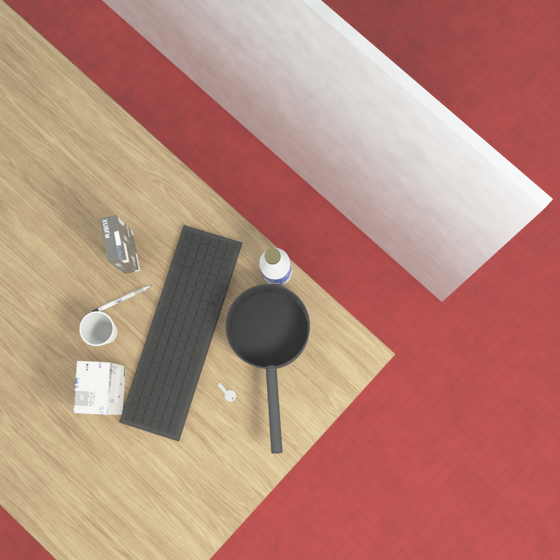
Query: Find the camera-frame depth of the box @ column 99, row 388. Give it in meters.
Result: 1.95 m.
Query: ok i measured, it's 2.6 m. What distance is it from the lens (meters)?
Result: 2.6 m.
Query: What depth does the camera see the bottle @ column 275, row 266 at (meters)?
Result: 2.59 m.
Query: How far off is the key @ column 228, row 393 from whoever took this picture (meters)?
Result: 2.8 m.
